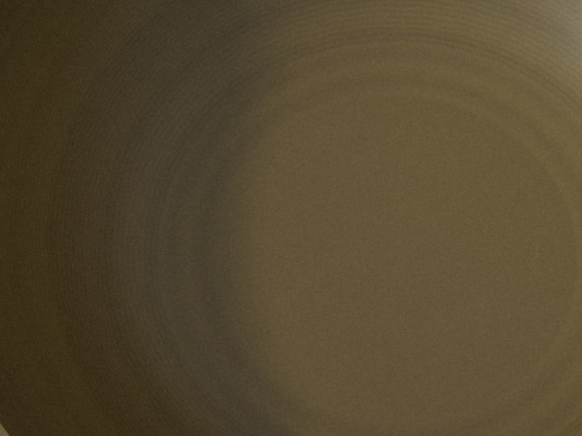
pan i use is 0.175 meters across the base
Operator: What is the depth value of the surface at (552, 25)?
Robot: Measured from the camera, the surface at (552, 25) is 0.303 meters away.
